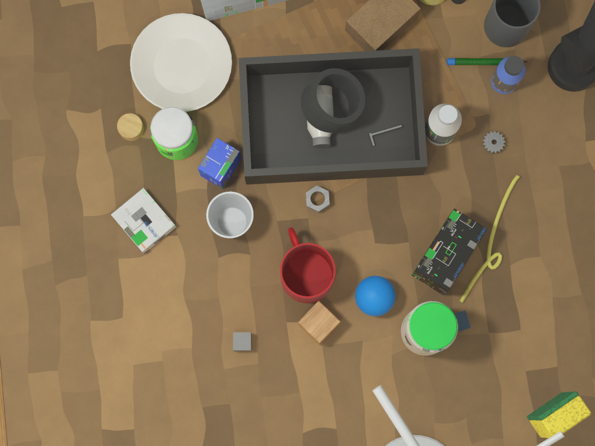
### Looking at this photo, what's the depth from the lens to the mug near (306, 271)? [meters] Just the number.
2.14

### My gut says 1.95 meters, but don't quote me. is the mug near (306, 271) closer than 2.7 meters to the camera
Yes.

